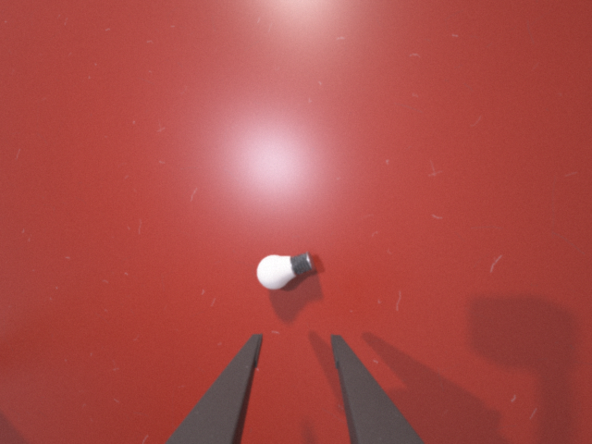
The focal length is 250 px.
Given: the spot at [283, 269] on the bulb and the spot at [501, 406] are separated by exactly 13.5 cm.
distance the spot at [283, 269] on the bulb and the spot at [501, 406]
13.5 cm

